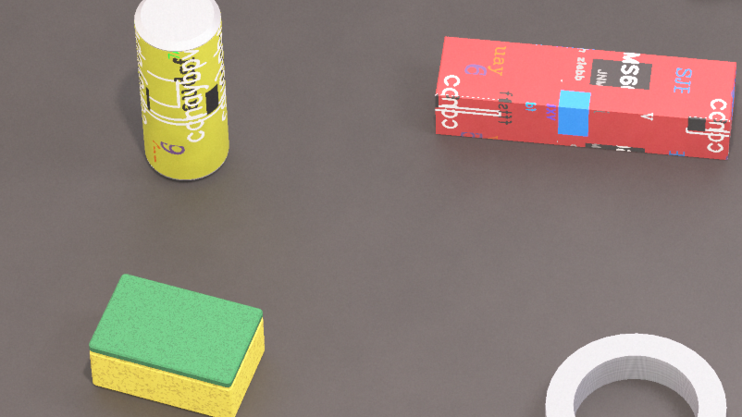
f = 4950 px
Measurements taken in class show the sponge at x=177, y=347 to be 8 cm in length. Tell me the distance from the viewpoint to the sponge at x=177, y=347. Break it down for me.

Real span = 8.0 cm (as stated)
Edge pixels: (97, 325), (256, 367)
Span in pixels = sqrt((256 - 97)^2 + (367 - 325)^2) = 164 px
Depth = focal length * real span / span in pixels = 4950 * 8.0 / 164 = 241.5 cm
